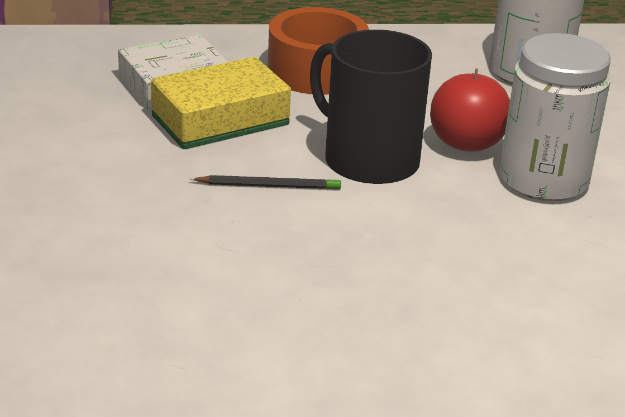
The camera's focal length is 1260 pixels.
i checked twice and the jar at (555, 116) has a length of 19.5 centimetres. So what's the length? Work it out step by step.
Actual size = 19.5 cm, as given
No estimate is needed, so the answer is 19.5 cm.
